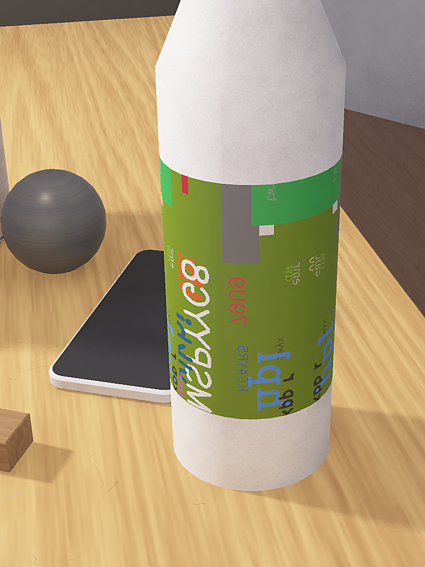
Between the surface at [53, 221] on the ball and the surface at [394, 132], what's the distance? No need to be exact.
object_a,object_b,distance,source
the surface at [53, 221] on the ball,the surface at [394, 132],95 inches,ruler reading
95 inches.

